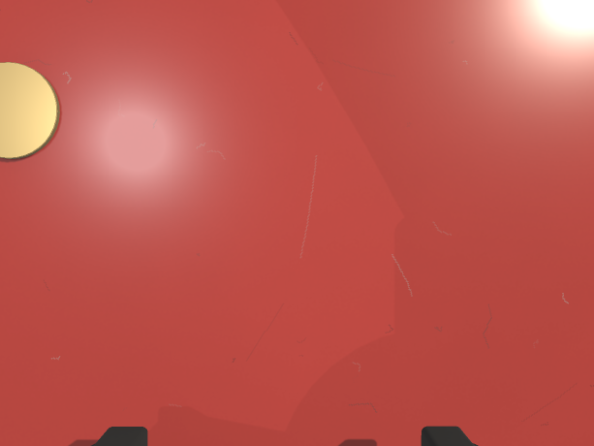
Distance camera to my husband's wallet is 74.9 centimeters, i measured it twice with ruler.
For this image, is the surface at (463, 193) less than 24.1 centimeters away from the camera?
Yes.
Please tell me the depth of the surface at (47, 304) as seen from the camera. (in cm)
15.2 centimeters.
